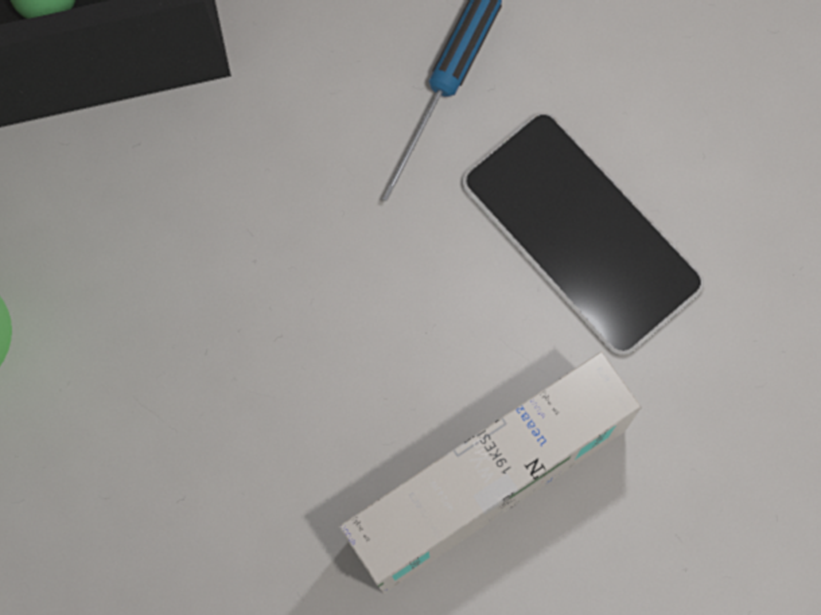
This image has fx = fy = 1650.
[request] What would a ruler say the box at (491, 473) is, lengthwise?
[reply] Roughly 17.5 cm.
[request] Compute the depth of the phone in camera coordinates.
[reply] Roughly 101.7 cm.
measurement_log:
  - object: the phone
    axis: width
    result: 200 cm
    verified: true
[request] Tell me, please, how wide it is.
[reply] 200 cm can't be right. It looks like about 7.3 cm.
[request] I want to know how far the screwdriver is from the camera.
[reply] Roughly 103.2 cm.
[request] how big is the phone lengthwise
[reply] Roughly 15.2 cm.
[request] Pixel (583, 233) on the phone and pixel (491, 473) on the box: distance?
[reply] Roughly 18.9 cm.
